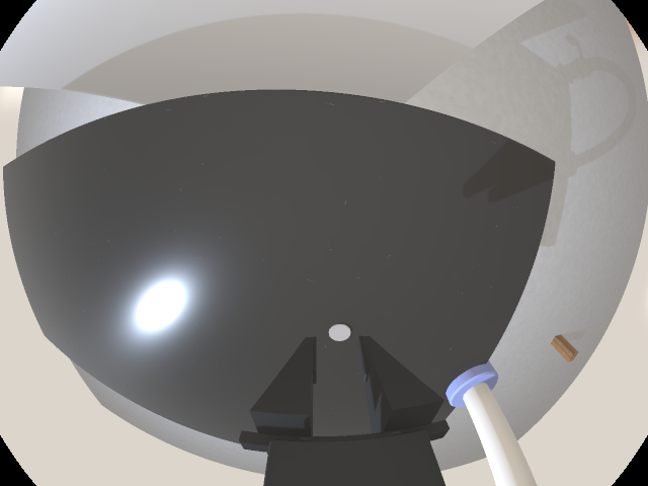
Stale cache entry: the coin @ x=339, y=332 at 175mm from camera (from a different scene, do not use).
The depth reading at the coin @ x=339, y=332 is 244mm.
